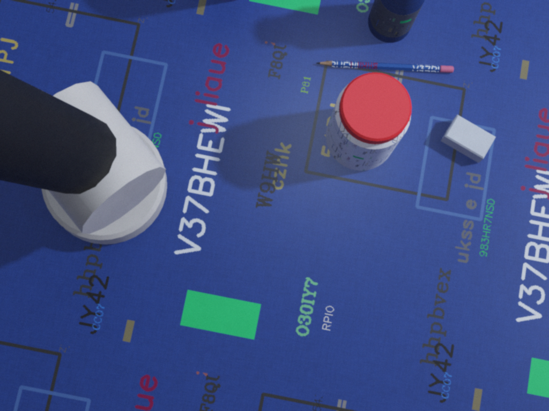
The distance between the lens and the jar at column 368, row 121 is 32.4 in.
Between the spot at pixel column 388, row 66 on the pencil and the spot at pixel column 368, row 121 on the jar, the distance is 5.7 in.
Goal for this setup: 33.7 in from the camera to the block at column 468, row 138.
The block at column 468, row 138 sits 36.2 in from the camera.
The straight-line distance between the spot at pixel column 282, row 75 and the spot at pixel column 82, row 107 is 9.9 in.
